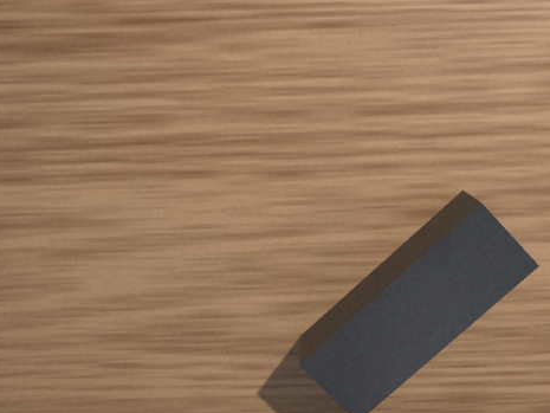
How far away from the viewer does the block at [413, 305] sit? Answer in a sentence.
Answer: The z-distance from the camera to the block at [413, 305] is 0.237 m.
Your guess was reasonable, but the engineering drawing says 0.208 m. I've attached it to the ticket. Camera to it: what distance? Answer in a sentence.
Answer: The camera sees the block at [413, 305] at a depth of 0.208 m.
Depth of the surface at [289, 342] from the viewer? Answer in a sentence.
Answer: Measured from the camera, the surface at [289, 342] is 0.242 m away.
